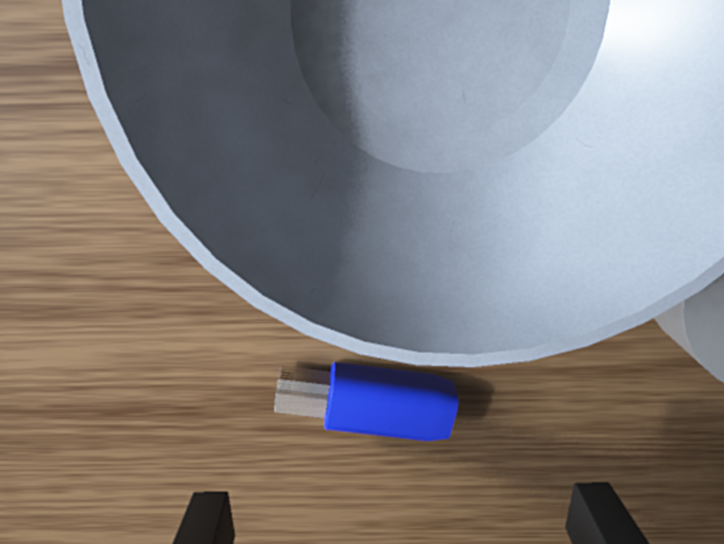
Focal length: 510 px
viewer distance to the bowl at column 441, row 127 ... 12 cm
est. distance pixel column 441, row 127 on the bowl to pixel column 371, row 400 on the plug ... 8 cm
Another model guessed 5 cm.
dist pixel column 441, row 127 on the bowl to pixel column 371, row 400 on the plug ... 8 cm
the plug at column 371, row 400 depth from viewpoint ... 14 cm
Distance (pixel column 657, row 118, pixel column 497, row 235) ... 4 cm
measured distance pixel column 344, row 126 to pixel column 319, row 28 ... 2 cm
